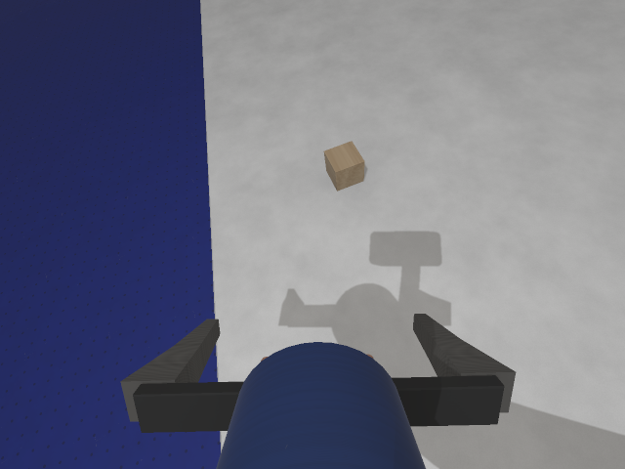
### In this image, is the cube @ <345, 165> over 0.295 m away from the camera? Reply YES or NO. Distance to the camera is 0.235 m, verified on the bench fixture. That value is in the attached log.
NO

